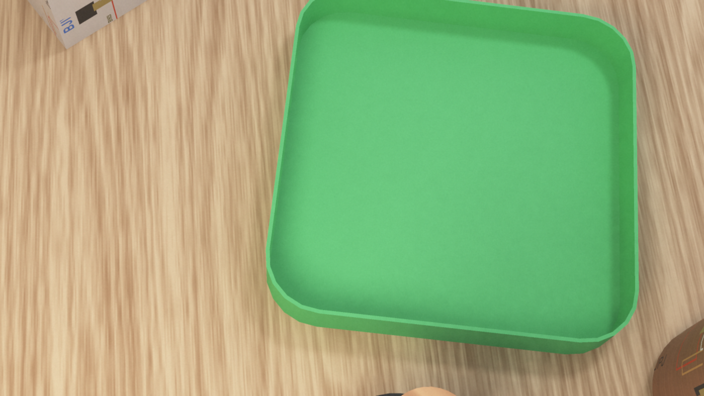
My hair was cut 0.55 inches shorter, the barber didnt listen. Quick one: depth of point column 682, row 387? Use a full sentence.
Relative to the camera, point column 682, row 387 sits at a depth of 20.3 inches.
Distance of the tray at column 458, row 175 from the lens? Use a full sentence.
Measured from the camera, the tray at column 458, row 175 is 23.6 inches away.
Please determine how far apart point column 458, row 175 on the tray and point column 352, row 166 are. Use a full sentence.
The Euclidean distance from point column 458, row 175 on the tray to point column 352, row 166 measures 2.5 inches.
